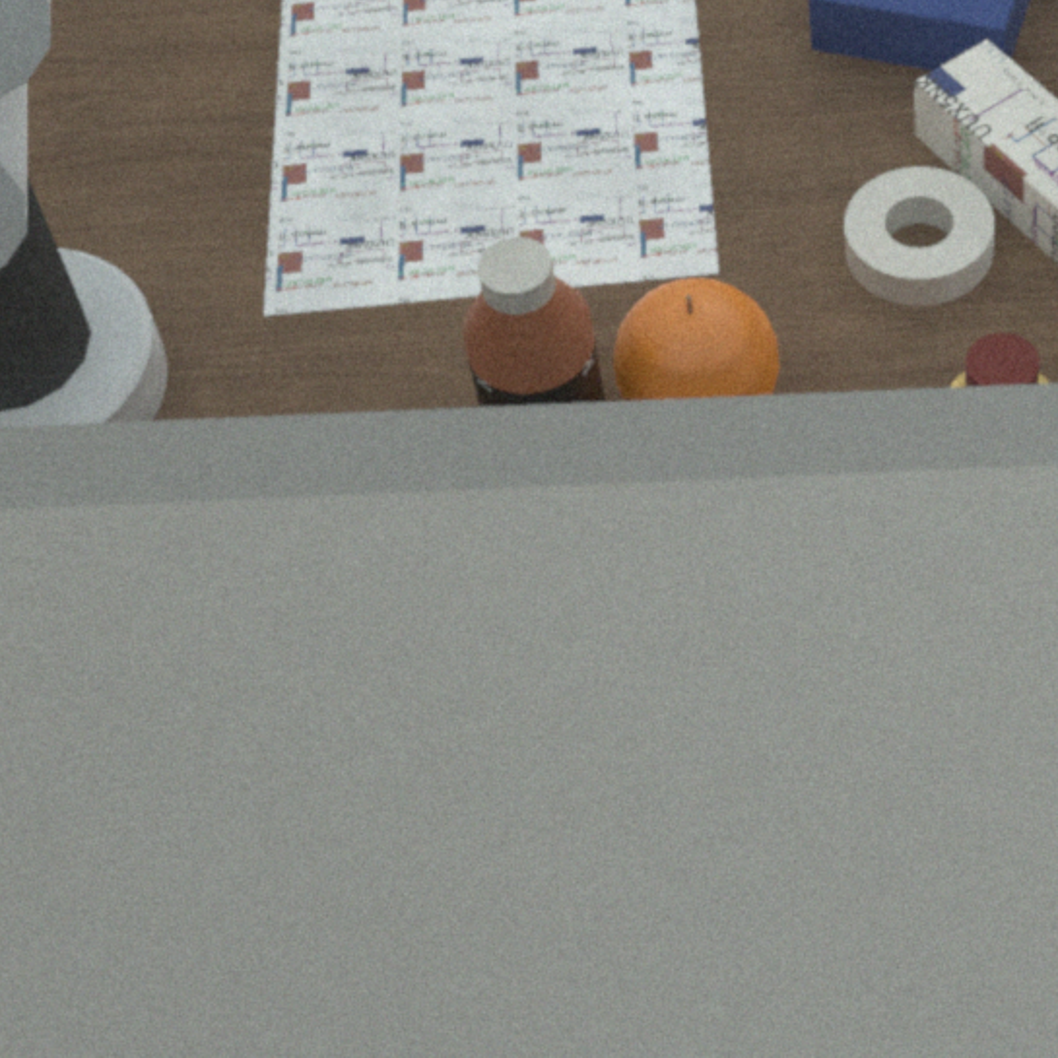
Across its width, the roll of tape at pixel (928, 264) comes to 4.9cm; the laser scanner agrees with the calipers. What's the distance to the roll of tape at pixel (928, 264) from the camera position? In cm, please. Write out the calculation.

Actual size = 4.9 cm (as stated)
Opposite edges: (845, 235), (992, 235)
Size in the image = 992 − 845 = 147 px
Focal length ≈ 2550 px
Depth = focal length × actual size ÷ size in the image = 2550 × 4.9 ÷ 147 = 85.0 cm
